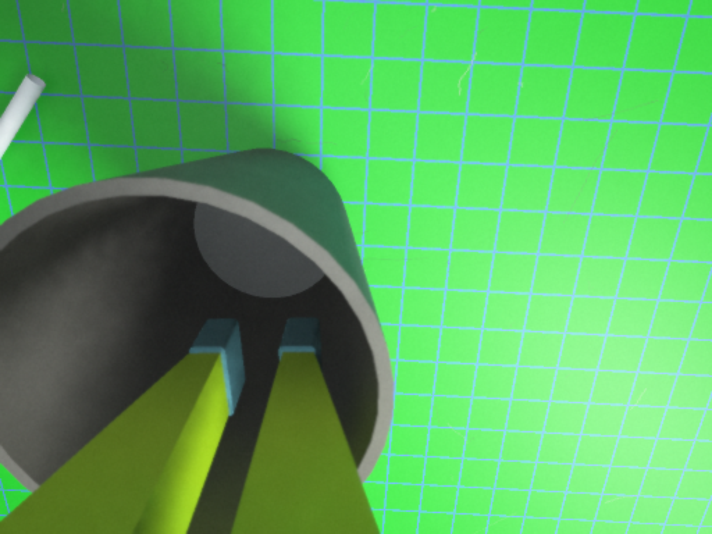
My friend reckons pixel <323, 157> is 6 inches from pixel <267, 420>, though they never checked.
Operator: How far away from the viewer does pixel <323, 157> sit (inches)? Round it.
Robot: 8 inches
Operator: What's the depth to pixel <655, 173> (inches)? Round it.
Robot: 8 inches
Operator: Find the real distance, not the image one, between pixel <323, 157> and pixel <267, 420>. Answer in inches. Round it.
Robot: 5 inches
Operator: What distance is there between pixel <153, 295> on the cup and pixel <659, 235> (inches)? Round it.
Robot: 7 inches
